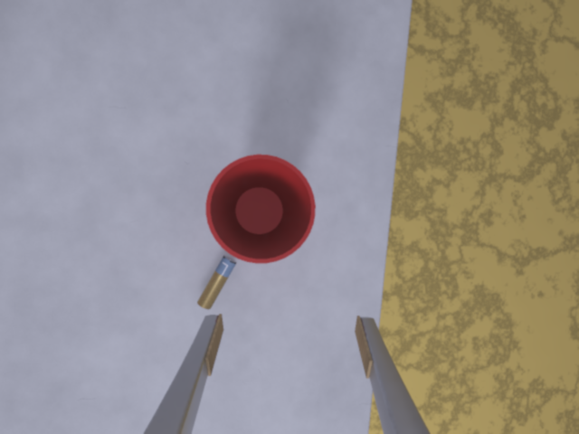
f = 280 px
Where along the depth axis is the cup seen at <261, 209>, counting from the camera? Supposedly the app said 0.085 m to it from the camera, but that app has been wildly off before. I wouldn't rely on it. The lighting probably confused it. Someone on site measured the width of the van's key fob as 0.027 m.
about 0.272 m
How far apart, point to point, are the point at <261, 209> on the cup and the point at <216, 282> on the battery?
about 0.08 m
